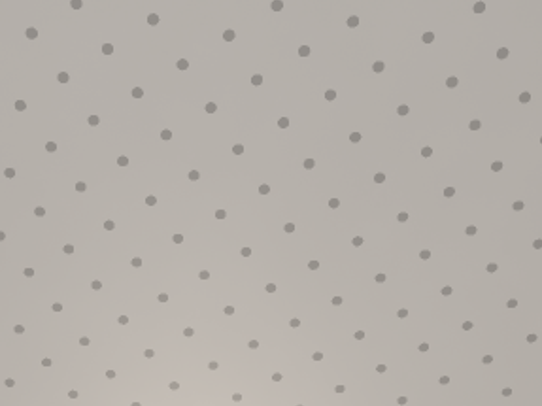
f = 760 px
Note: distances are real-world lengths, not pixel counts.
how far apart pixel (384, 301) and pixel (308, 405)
1.8 inches
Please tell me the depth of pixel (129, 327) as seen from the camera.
9.5 inches
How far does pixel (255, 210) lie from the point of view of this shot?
9.1 inches
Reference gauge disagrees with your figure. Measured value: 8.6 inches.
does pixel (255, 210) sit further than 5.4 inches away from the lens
yes
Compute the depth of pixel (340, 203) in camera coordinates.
8.7 inches
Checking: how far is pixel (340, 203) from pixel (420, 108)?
1.3 inches
